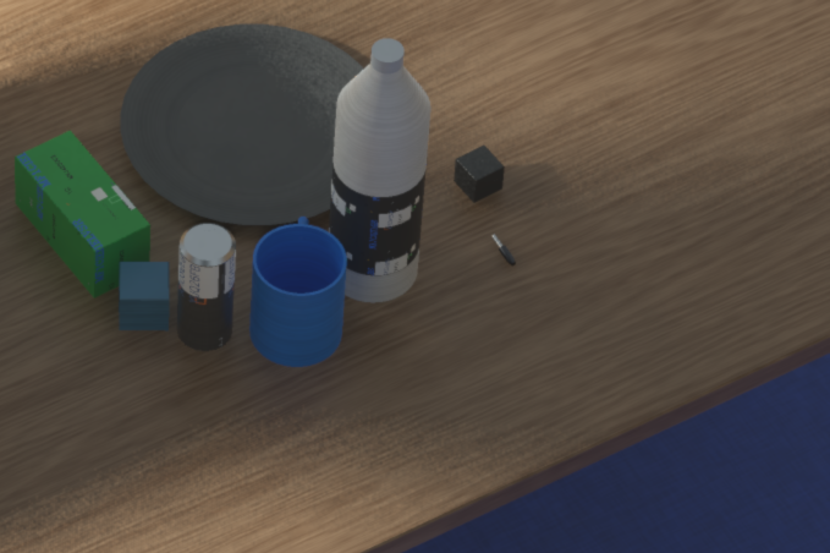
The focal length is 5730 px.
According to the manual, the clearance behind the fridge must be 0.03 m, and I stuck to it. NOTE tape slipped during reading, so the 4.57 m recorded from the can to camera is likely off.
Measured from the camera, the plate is 5.64 m away.
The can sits 5.38 m from the camera.
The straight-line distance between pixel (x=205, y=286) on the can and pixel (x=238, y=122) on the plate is 0.31 m.
